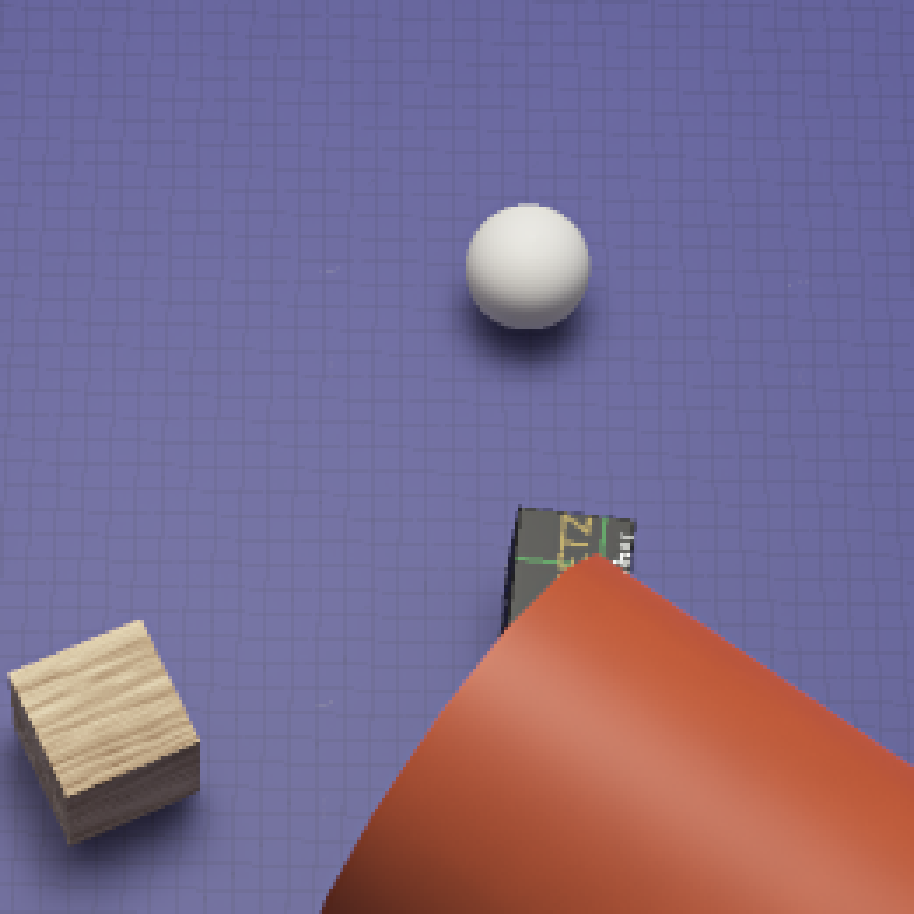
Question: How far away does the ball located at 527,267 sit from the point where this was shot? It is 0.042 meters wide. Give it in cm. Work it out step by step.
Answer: Real size = 4.2 cm (as stated)
Opposite edges: (467, 266), (590, 266)
Apparent size = 590 − 467 = 123 px
Focal length ≈ 3900 px
Distance from the camera = focal length × real size / apparent size = 3900 × 4.2 / 123 = 133.2 cm
